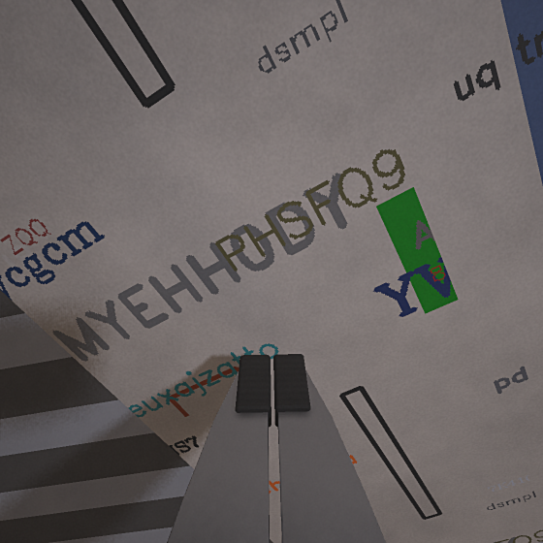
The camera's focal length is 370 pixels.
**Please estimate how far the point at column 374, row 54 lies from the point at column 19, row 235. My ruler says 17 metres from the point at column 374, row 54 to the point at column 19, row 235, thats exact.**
17 metres can't be right. It looks like about 0.092 metres.

